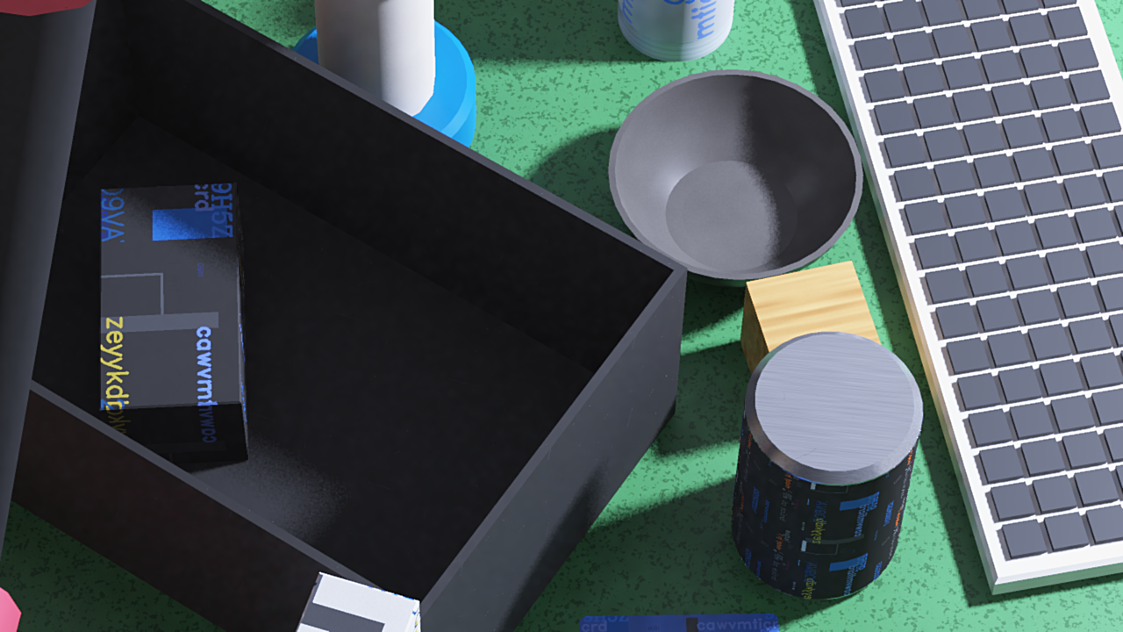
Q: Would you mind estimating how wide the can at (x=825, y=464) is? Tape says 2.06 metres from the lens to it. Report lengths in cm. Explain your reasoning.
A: Depth = 206.0 cm, as given
Opposite edges: (738, 451), (910, 479)
Size in the image = √((910 - 738)² + (479 - 451)²) = 174 px
Focal length ≈ 3560 px
Real size = depth · size in the image / focal length = 206.0 · 174 / 3560 = 10.1 cm
